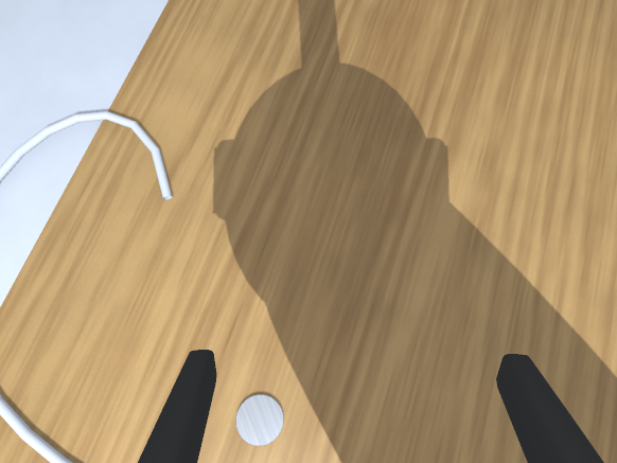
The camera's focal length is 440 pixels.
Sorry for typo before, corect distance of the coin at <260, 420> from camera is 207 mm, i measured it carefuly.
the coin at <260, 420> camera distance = 207 mm.
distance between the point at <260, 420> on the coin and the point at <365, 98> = 185 mm.
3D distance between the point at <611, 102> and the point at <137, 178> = 283 mm.
